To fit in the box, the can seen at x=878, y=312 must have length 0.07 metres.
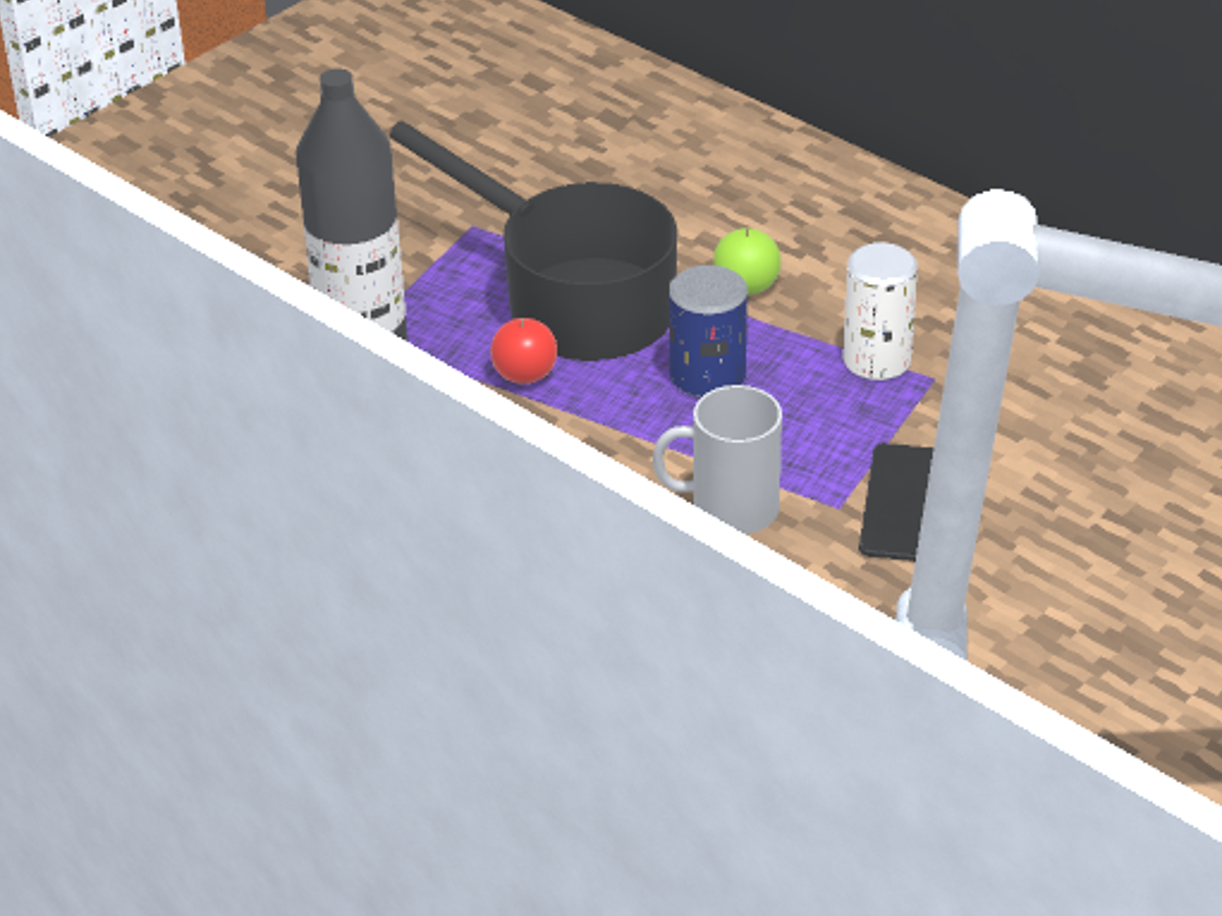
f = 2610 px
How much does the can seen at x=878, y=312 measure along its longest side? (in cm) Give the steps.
Distance from the camera ≈ 248.8 cm
Endpoints: (877, 379), (883, 245)
Size in the image = √((883 - 877)² + (379 - 245)²) = 134 px
Actual size = distance from the camera · size in the image / focal length = 248.8 · 134 / 2610 = 12.8 cm
